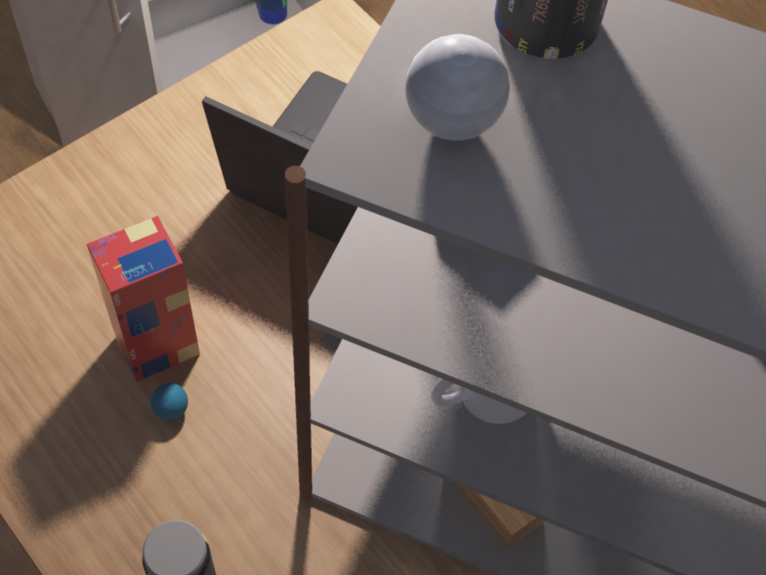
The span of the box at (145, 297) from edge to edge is 3.3 inches.
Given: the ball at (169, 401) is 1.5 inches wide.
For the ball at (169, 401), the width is 1.5 inches.
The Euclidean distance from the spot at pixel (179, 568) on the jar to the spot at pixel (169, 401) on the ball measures 8.7 inches.
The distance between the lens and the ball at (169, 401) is 49.6 inches.
